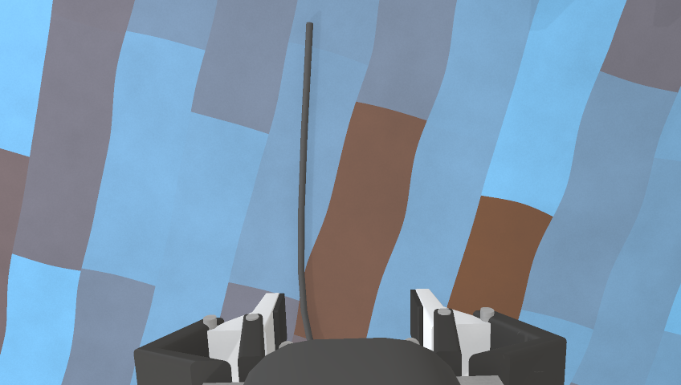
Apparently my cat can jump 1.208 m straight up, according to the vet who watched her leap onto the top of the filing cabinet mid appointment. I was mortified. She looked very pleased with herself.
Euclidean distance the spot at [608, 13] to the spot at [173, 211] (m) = 0.285
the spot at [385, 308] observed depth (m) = 0.256
